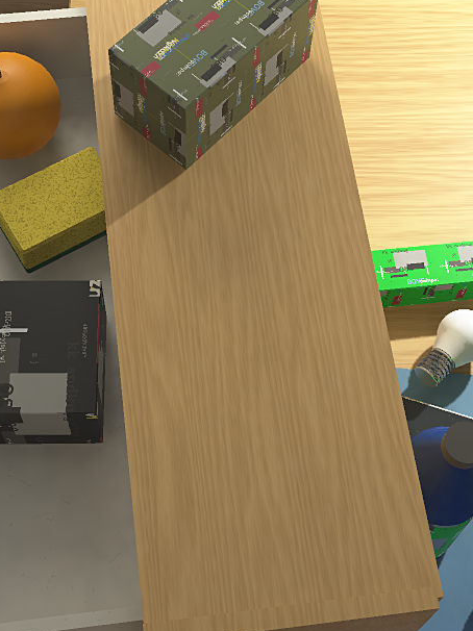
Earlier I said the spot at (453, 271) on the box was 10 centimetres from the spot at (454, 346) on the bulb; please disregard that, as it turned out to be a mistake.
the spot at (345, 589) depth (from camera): 65 centimetres
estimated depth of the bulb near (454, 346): 103 centimetres
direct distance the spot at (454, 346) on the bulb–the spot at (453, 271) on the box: 8 centimetres
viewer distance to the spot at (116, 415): 79 centimetres
